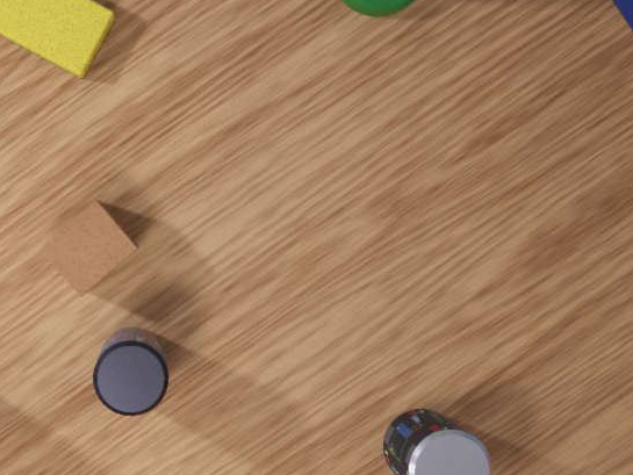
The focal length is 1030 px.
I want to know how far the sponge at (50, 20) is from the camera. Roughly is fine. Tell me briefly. I'd estimate 95 centimeters.
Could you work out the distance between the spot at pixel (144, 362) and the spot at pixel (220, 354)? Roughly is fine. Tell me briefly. roughly 14 centimeters
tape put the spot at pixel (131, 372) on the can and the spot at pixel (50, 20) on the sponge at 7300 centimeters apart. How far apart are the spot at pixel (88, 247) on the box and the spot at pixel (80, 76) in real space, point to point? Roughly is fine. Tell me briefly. Estimated: 17 centimeters.
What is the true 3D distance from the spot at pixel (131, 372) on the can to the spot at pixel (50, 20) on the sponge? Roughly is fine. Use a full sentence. About 34 centimeters, going by the photo. Is 7300 centimeters a typo?
